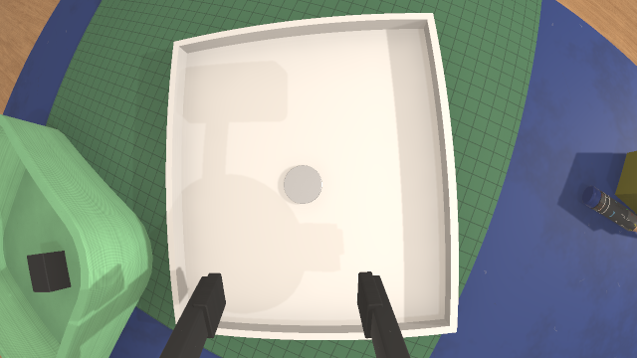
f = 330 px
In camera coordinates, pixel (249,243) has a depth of 21 centimeters.
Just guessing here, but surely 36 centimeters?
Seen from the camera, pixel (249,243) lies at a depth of 21 centimeters.
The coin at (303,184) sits 20 centimeters from the camera.
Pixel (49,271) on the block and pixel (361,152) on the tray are 26 centimeters apart.
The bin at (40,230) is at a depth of 23 centimeters.
